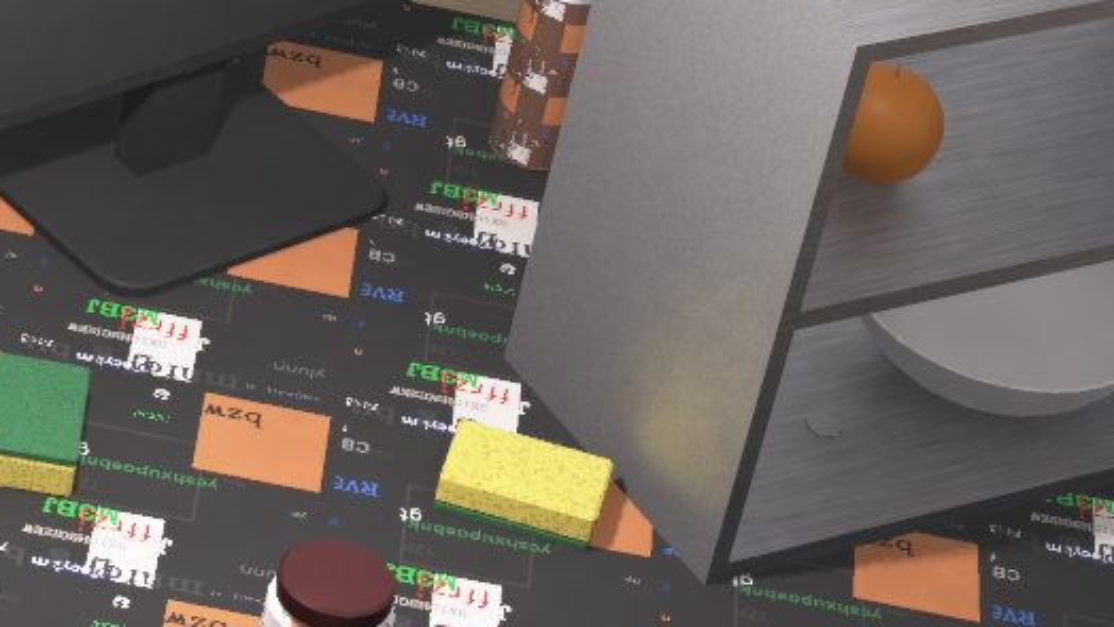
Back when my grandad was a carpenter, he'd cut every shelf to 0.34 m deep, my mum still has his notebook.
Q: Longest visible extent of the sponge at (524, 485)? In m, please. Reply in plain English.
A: About 0.09 m.
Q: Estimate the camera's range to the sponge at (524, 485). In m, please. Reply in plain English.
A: The camera is 2.92 m from the sponge at (524, 485).
